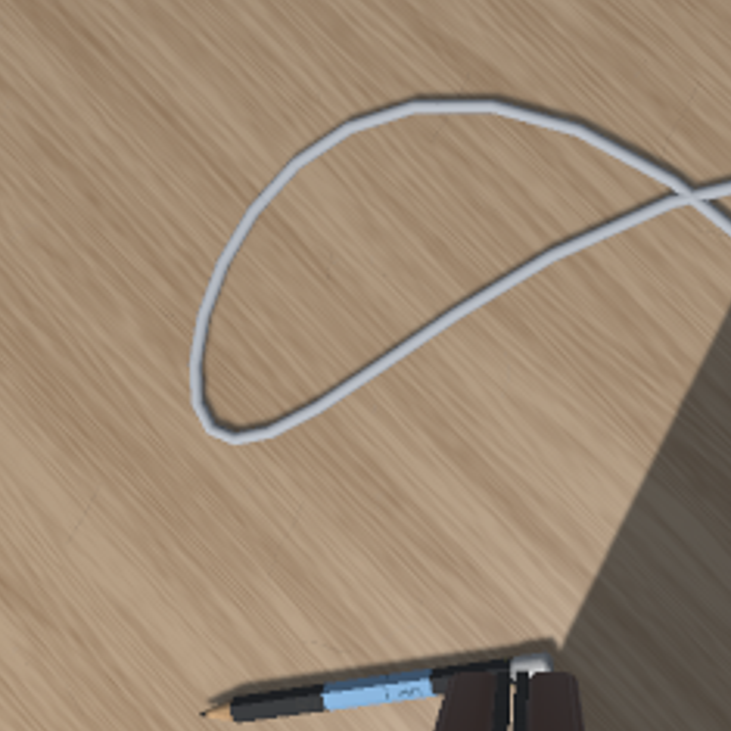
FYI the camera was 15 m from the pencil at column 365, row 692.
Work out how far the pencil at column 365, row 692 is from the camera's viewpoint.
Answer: I think there's been a mix-up: it looks like 0.414 m, not 15 m.
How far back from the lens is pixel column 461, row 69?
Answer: 0.396 m.
